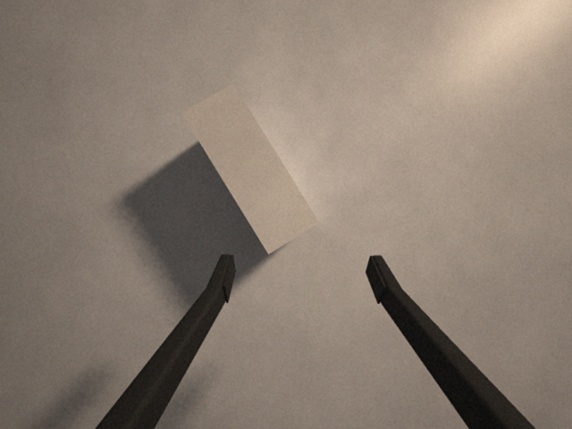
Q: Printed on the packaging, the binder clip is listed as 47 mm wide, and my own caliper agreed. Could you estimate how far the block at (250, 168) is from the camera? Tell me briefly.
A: The depth is 161 mm.
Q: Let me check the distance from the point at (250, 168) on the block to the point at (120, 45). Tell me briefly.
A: Around 180 mm.
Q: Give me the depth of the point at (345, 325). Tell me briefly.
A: It's 206 mm away.
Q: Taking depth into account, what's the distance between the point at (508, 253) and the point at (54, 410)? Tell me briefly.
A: 419 mm
